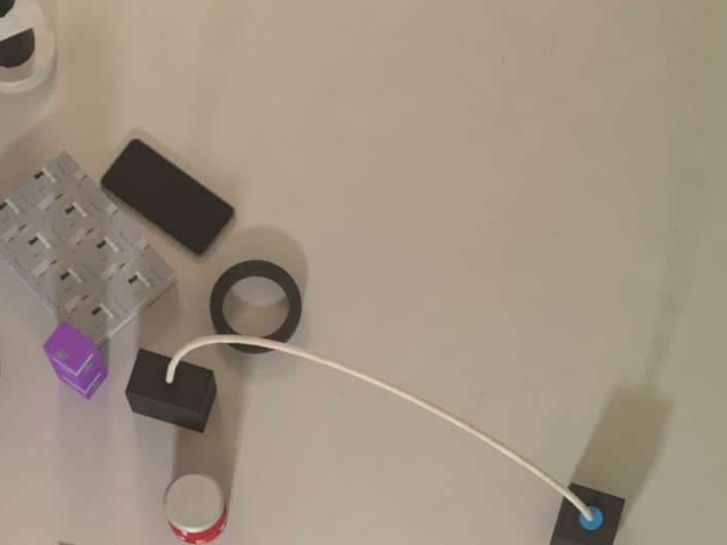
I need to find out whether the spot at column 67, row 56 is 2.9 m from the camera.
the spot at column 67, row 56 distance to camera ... 3.05 m.
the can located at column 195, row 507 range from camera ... 2.81 m.
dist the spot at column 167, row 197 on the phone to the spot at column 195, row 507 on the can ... 0.39 m.
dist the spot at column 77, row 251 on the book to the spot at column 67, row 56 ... 0.24 m.
